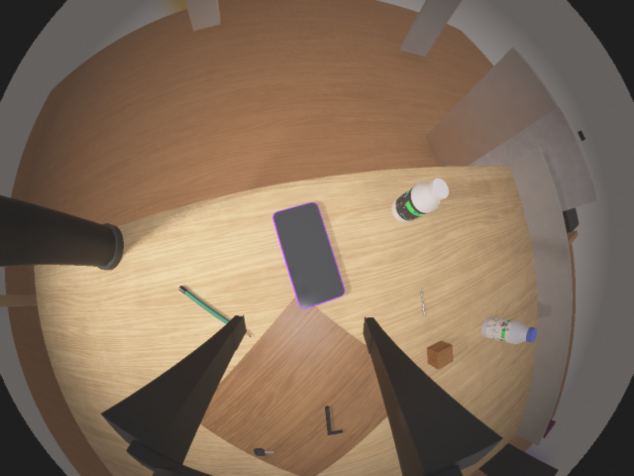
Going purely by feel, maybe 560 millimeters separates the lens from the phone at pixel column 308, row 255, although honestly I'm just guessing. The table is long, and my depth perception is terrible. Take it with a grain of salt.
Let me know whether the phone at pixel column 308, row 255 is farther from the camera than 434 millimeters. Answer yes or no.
No.

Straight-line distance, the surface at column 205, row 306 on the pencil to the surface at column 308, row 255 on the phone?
It's about 182 millimeters.

